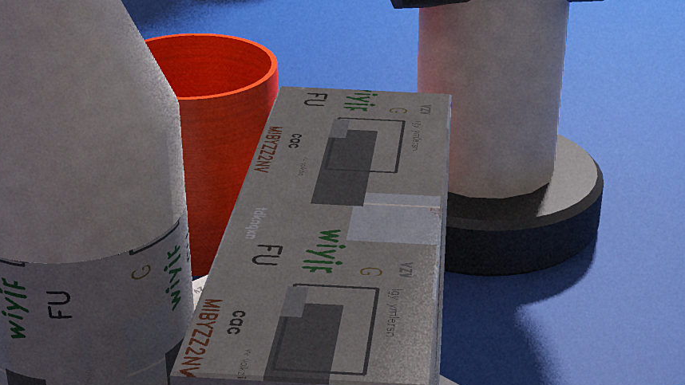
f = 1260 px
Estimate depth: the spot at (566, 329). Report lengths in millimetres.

637

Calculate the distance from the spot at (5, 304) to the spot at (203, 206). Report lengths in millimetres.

247

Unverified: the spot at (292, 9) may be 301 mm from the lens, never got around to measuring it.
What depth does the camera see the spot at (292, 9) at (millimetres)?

1048

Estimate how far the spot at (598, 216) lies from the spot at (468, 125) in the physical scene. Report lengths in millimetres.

100

